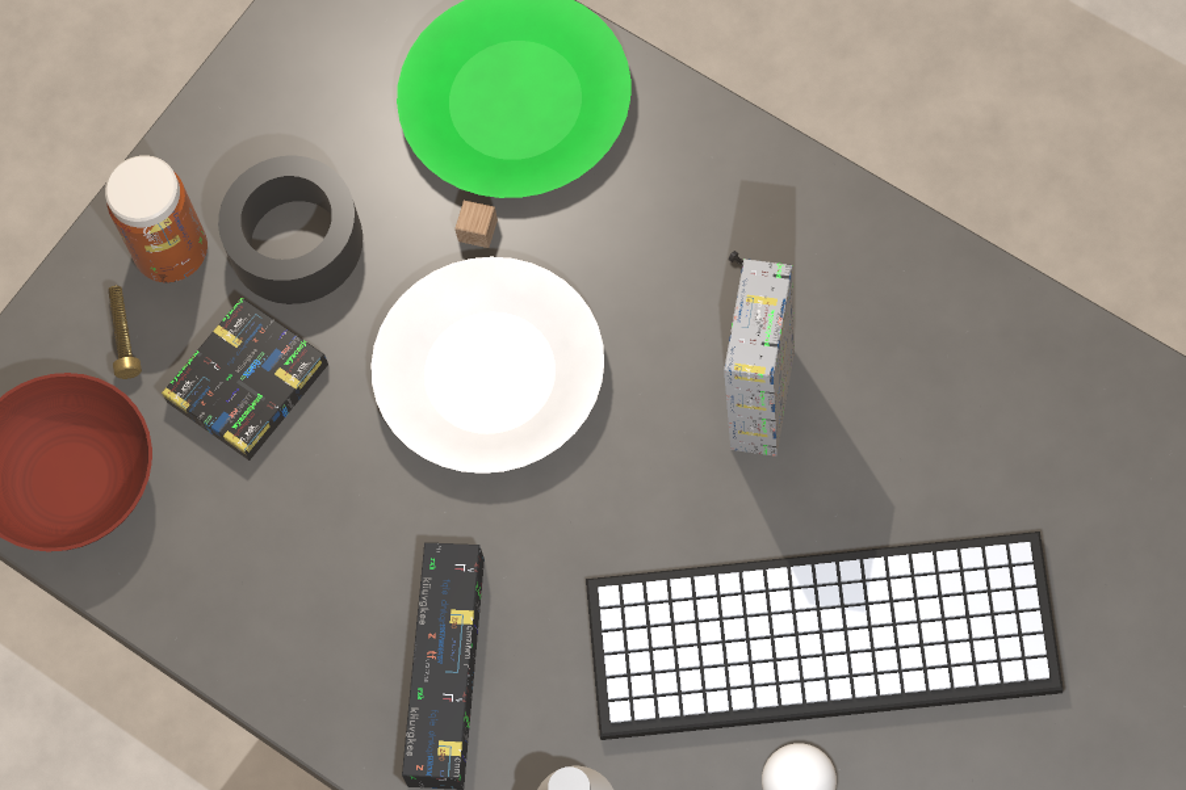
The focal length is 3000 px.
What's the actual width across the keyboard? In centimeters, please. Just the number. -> 13
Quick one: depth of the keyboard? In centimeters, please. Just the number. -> 234
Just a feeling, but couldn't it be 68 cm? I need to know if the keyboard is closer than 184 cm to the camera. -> no
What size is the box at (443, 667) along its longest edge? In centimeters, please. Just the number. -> 20
